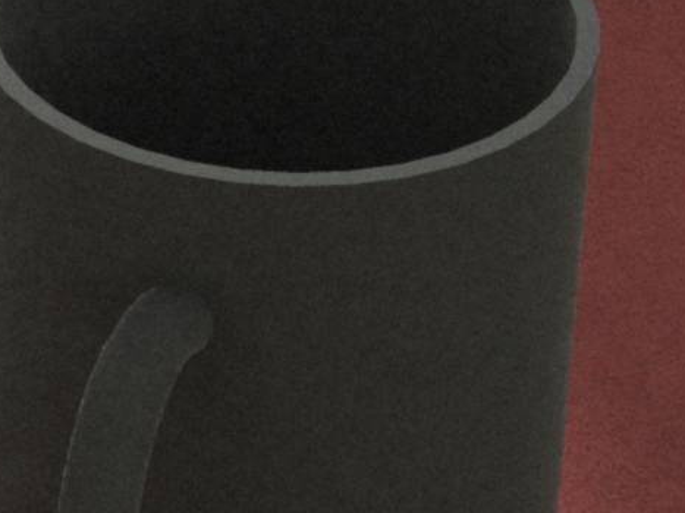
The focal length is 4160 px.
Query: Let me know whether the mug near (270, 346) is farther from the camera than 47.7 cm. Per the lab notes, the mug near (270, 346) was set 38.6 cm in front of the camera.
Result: No
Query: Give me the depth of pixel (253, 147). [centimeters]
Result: ~44.3 cm
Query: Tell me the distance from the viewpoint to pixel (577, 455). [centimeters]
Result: ~48.5 cm
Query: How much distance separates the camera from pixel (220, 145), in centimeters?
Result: ~44.2 cm
